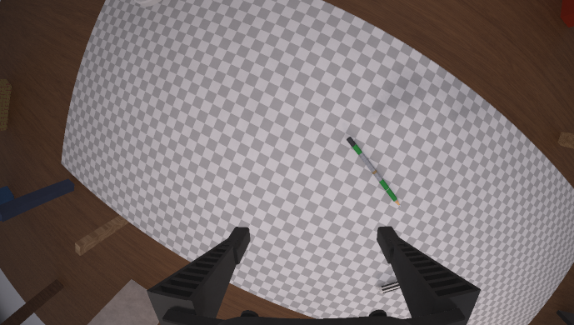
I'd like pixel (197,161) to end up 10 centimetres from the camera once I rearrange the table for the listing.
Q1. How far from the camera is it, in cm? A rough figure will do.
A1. approx. 39 centimetres

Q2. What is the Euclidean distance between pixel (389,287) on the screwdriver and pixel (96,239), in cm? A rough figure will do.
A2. approx. 134 centimetres

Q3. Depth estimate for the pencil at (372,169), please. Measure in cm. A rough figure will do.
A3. approx. 35 centimetres

